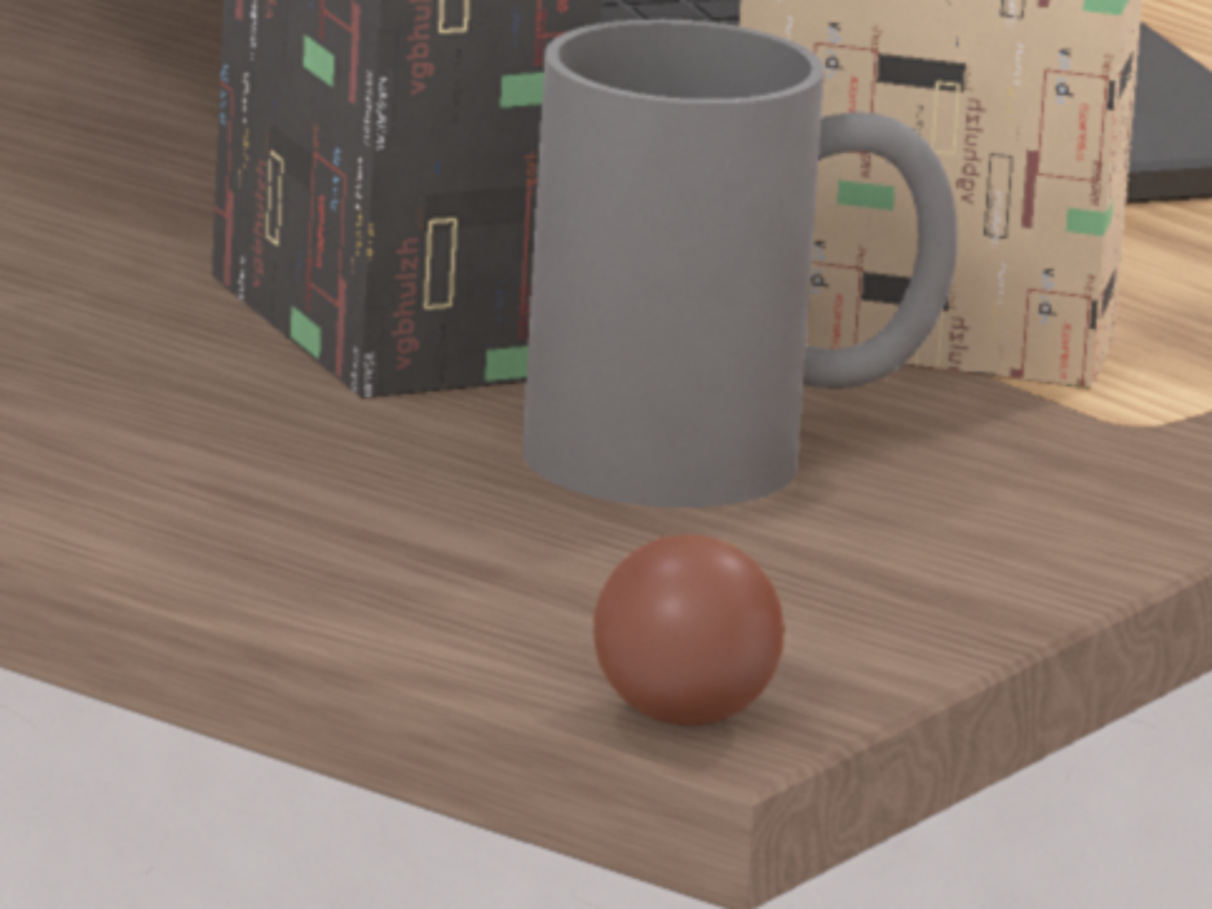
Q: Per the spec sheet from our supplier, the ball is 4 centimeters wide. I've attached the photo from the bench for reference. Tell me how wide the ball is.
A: No need to estimate: it's 4 centimeters.
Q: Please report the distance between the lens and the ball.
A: The depth is 171 centimeters.
